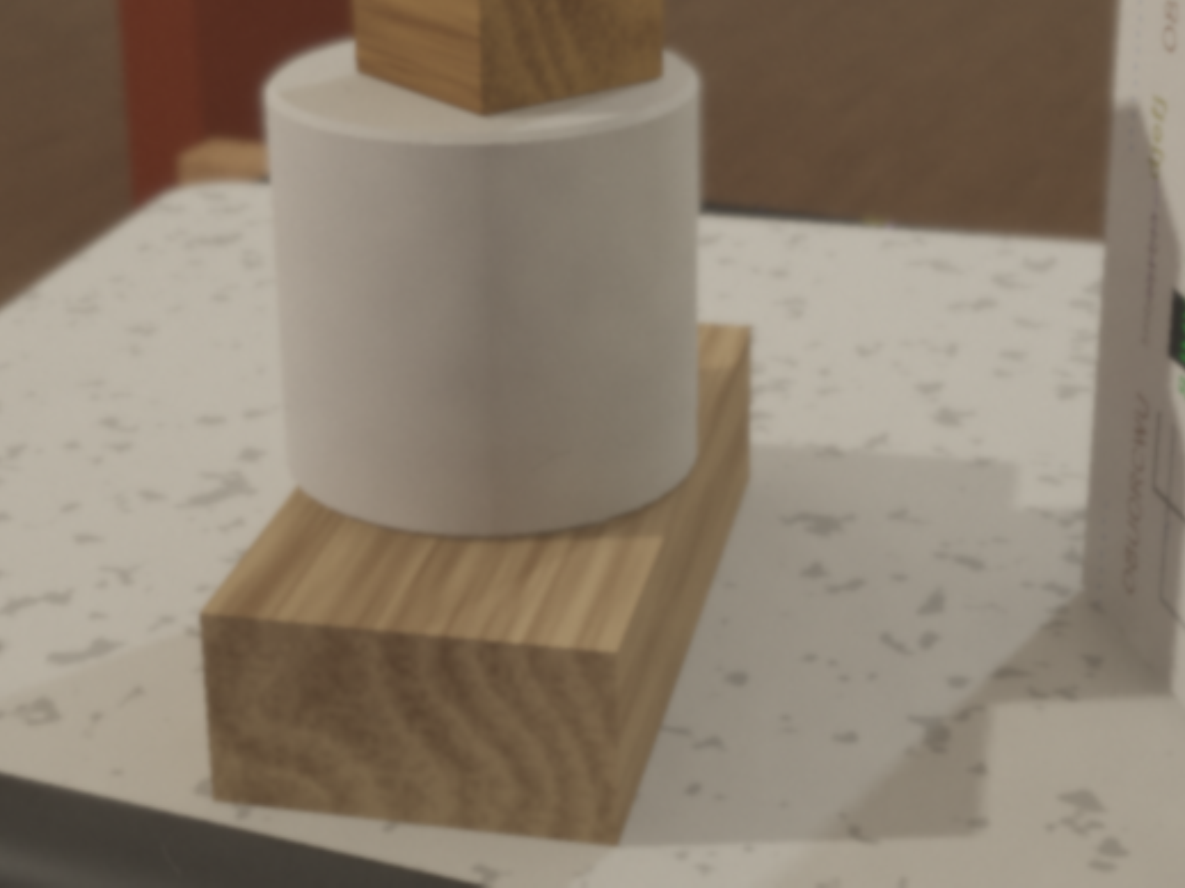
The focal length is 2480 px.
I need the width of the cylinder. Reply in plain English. The width of the cylinder is 61 mm.
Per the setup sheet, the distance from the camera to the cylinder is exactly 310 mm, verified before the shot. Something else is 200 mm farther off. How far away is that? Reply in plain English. That comes to 510 mm.
